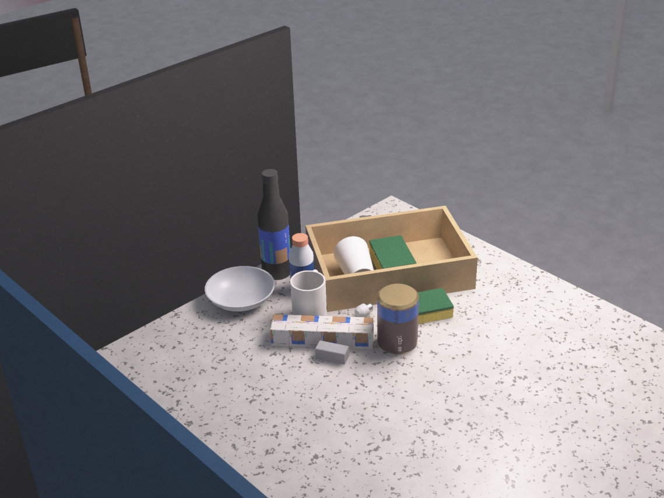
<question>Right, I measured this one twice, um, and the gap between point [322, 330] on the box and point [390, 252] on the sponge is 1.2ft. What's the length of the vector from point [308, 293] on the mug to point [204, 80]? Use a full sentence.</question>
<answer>Taking depth into account, point [308, 293] on the mug and point [204, 80] are 2.7ft apart.</answer>
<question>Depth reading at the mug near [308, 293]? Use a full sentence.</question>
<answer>The depth of the mug near [308, 293] is 7.5ft.</answer>
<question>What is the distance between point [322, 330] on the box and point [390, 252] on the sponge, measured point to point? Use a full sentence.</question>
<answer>A straight line from point [322, 330] on the box to point [390, 252] on the sponge would be 1.2ft long.</answer>
